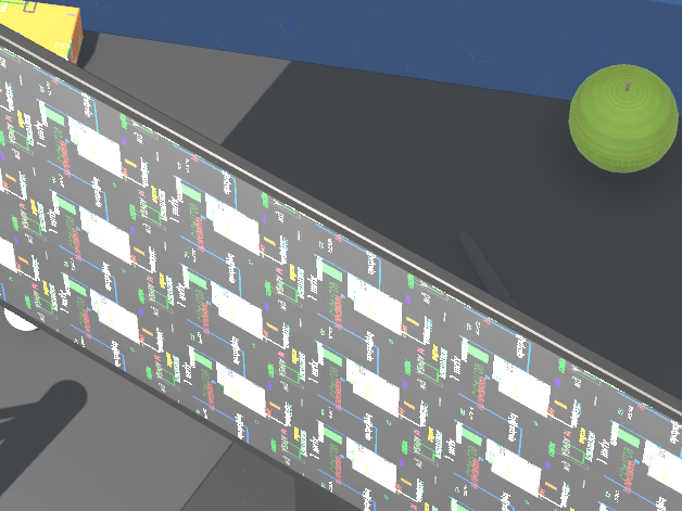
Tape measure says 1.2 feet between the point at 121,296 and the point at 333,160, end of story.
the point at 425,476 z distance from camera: 5.9 feet
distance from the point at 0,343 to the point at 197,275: 1.2 feet
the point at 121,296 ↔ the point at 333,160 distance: 1.2 feet
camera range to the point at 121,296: 6.1 feet
